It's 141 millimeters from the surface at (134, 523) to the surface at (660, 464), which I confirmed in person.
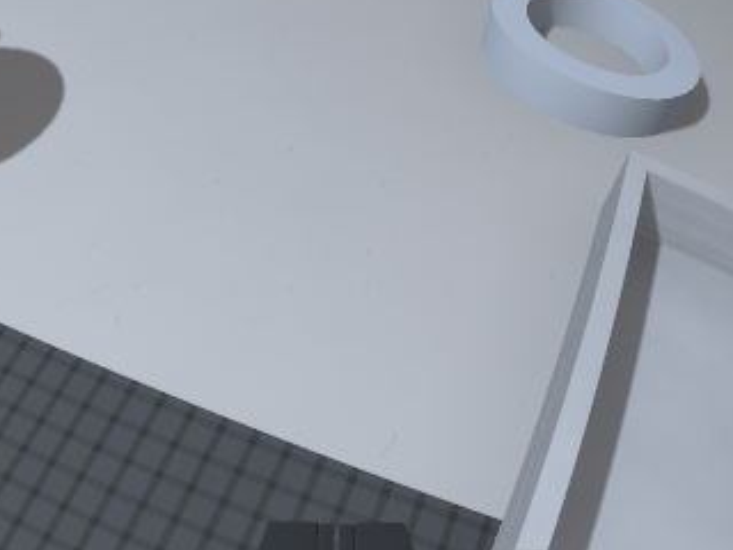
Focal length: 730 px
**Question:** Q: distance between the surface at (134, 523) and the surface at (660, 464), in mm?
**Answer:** 141 millimeters

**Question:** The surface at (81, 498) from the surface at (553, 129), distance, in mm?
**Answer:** 214 millimeters

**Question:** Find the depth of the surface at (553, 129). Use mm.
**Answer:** 278 millimeters

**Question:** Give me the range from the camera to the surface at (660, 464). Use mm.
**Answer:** 188 millimeters

